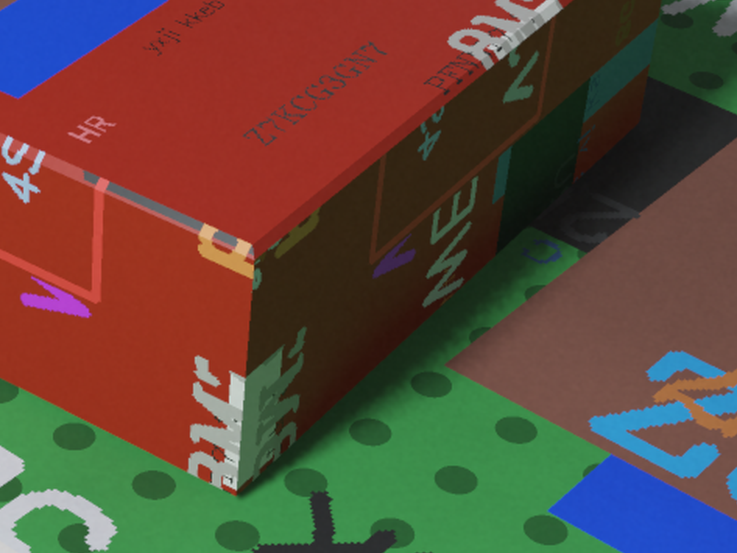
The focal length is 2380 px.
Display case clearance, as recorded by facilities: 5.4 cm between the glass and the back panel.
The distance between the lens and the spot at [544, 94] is 24.7 cm.
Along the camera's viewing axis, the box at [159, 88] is 22.2 cm out.
